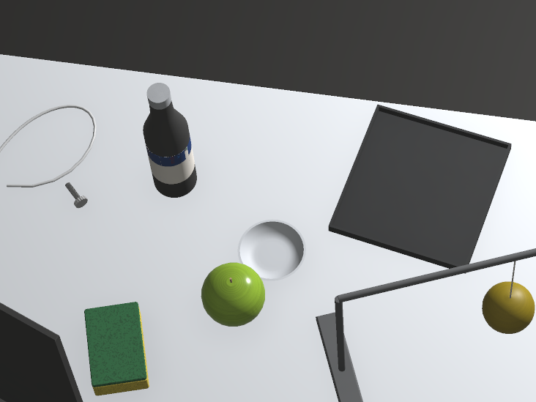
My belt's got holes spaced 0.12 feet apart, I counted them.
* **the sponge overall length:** 0.4 feet
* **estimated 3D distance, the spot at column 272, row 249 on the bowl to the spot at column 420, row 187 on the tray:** 0.7 feet
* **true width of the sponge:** 0.2 feet
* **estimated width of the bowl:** 0.3 feet
